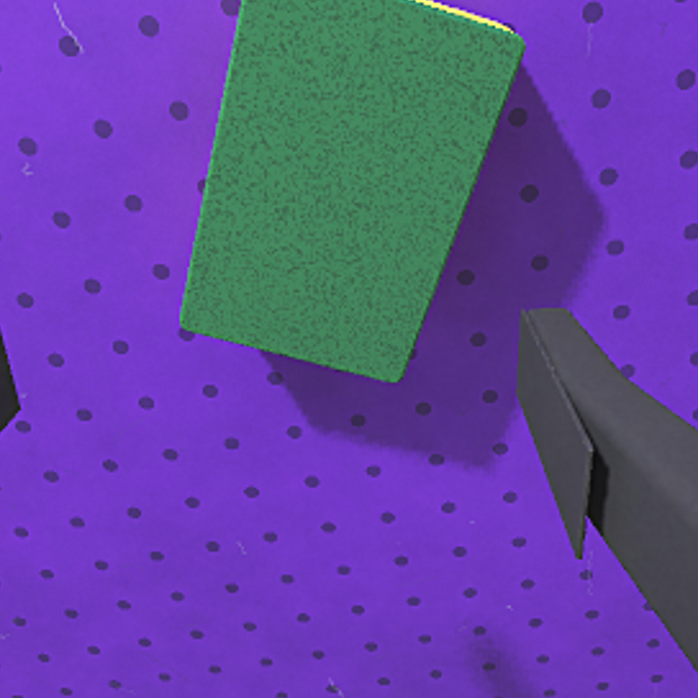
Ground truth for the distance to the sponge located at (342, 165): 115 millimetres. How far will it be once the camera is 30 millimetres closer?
That comes to 85 millimetres.
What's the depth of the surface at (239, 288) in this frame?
It's 130 millimetres away.
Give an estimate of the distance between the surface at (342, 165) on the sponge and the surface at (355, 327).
Straight line: 33 millimetres.
